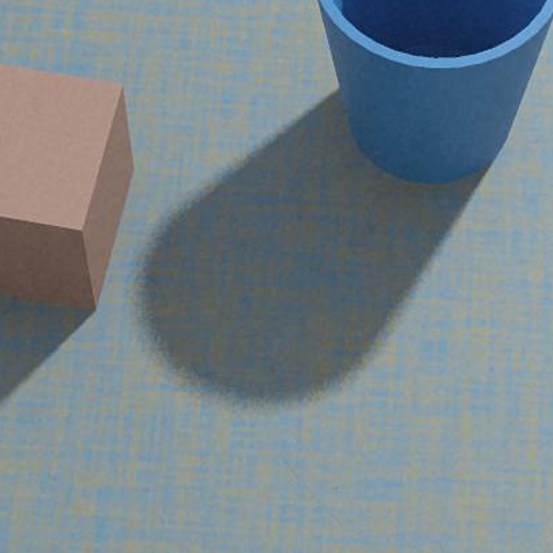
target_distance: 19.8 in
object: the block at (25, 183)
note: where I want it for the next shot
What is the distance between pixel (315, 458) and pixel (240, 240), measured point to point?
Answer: Around 2.7 in
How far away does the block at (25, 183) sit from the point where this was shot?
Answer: Around 27.1 in
